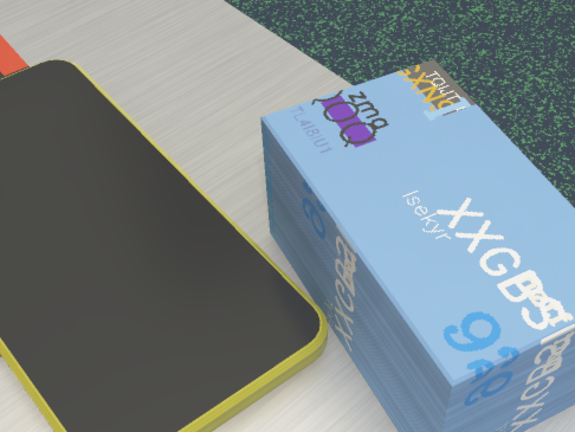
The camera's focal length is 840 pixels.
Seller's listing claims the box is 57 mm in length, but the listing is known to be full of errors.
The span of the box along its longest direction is 101 mm.
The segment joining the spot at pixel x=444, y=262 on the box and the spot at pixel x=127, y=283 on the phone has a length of 92 mm.
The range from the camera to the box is 188 mm.
